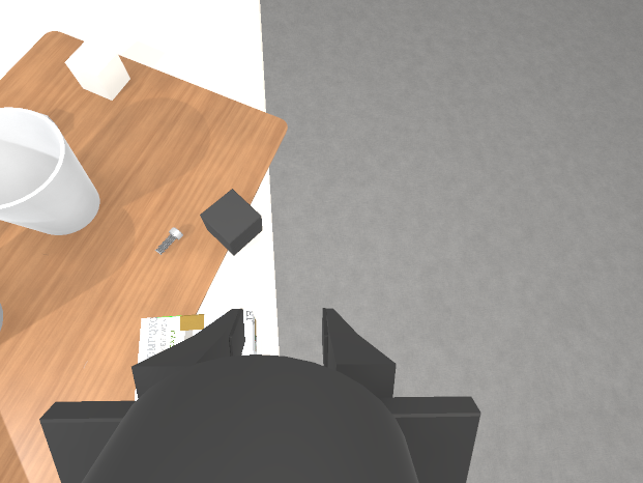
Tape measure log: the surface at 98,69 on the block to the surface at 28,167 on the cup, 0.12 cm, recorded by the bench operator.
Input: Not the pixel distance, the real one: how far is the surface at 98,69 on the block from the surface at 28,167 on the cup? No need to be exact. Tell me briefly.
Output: 0.12 cm can't be right. It looks like about 0.12 m.
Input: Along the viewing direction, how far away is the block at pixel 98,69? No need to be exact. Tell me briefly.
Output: About 0.34 m.
